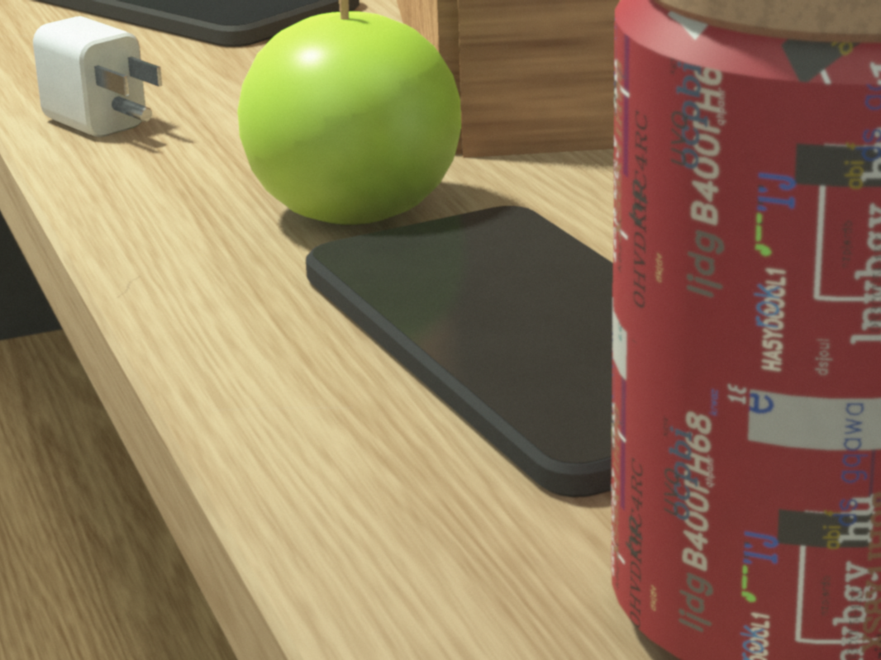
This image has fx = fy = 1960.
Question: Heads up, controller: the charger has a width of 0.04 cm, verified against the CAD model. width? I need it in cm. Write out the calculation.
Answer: 0.04 cm can't be right, so I'll go by the picture.
Depth: about 63.8 cm
Edges: (35, 58), (144, 95)
Apparent size = sqrt((144 - 35)^2 + (95 - 58)^2) = 115 px
Actual size = depth * apparent size / focal length = 63.8 * 115 / 1960 = 3.7 cm
